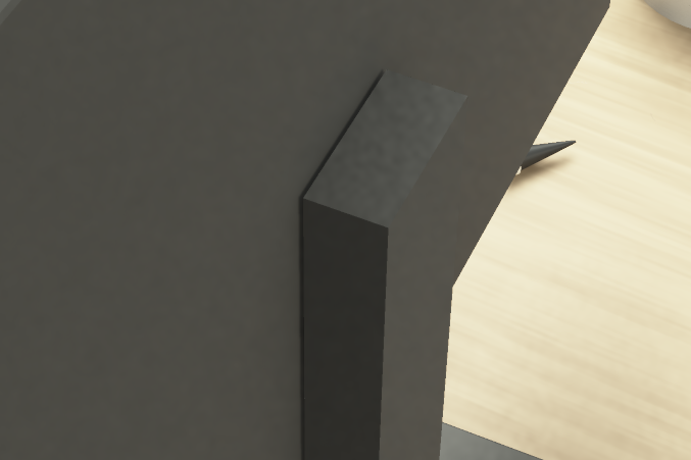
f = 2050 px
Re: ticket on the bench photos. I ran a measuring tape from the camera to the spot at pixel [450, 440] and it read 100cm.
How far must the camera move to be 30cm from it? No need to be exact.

70cm

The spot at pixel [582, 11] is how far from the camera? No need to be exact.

Approximately 99cm

